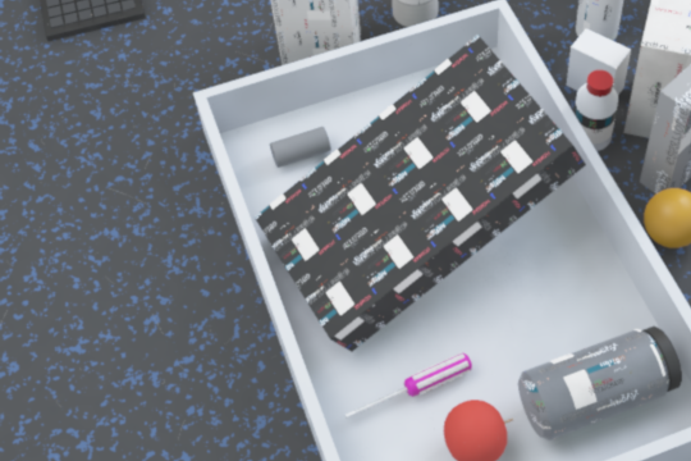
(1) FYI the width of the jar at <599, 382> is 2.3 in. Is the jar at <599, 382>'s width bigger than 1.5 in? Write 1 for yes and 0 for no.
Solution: 1
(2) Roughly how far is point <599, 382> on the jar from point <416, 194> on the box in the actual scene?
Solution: 8.7 in
